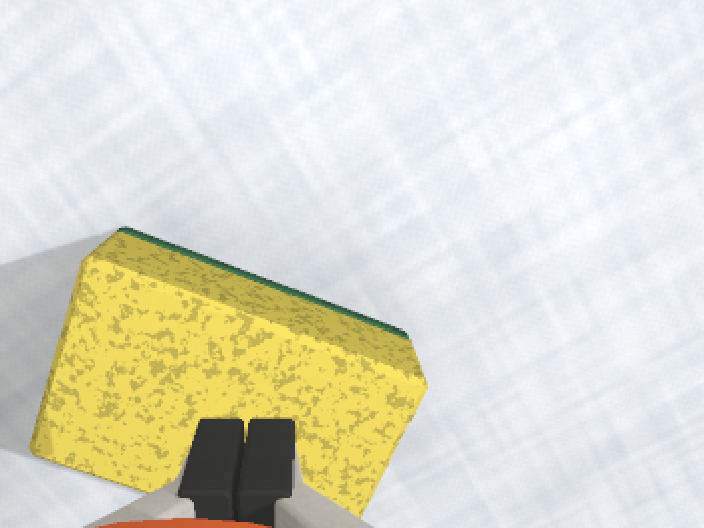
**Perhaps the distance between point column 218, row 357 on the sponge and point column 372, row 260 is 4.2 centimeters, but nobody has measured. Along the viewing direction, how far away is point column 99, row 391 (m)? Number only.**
0.169

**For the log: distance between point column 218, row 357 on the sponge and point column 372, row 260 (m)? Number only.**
0.058

